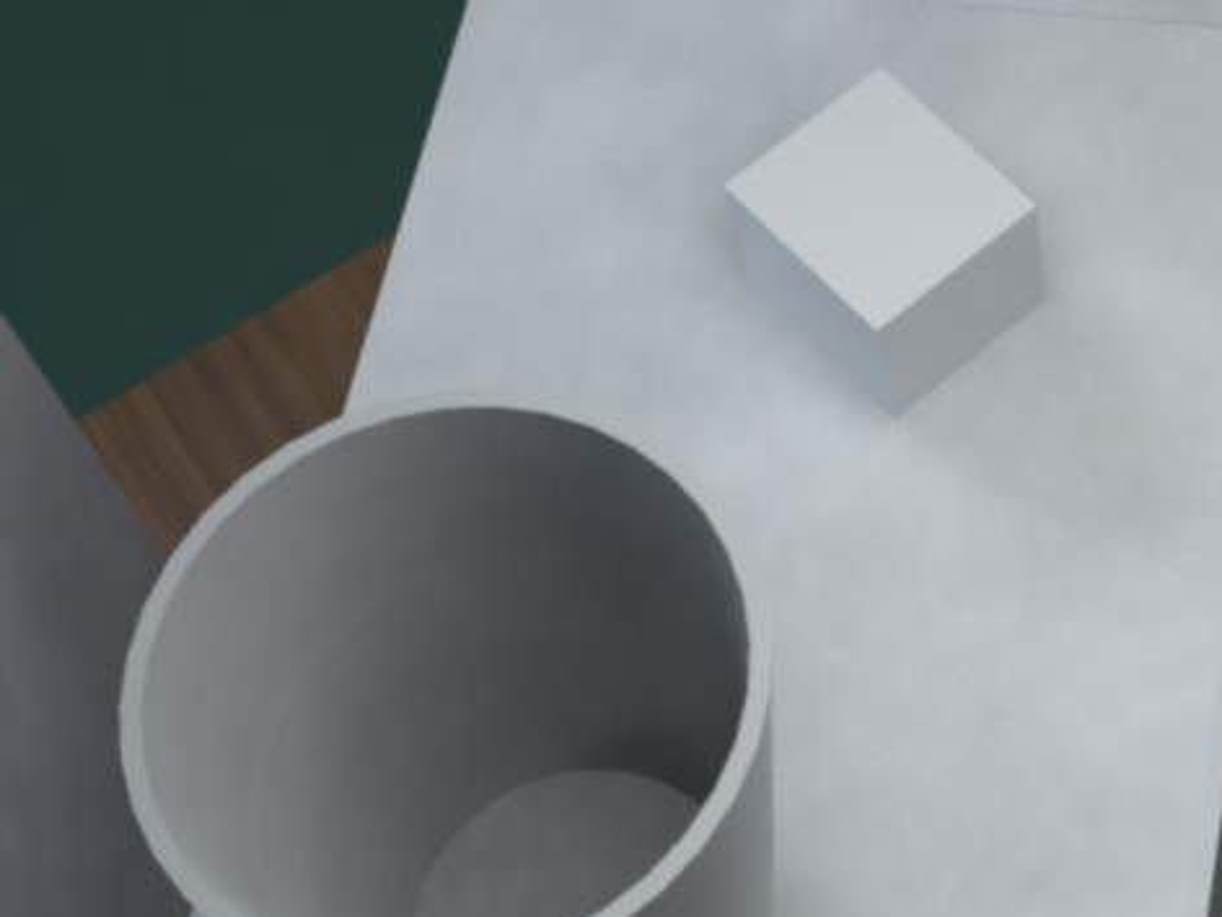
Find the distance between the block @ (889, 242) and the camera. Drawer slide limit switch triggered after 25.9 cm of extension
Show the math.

Physical span ≈ 5.2 cm
Edges: (786, 141), (993, 340)
Span in pixels = √((993 - 786)² + (340 - 141)²) = 287 px
Focal length ≈ 2940 px
Distance from the camera = focal length · physical span / span in pixels = 2940 · 5.2 / 287 = 53.3 cm
